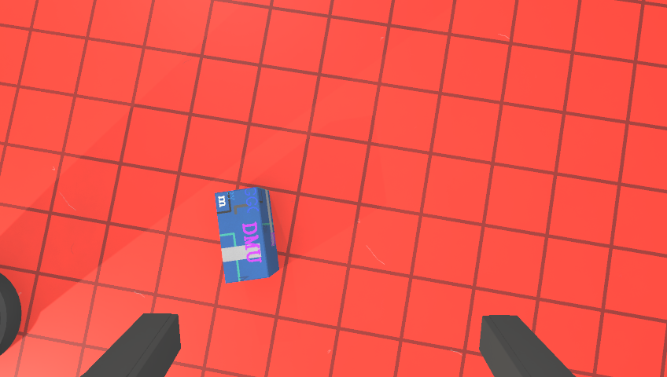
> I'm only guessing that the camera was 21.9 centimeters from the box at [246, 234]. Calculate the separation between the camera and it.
About 33.8 centimeters.
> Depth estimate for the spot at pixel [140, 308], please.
That's 38.8 centimeters.
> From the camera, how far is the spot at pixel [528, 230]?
Somewhere near 38 centimeters.
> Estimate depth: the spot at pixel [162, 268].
Around 39 centimeters.
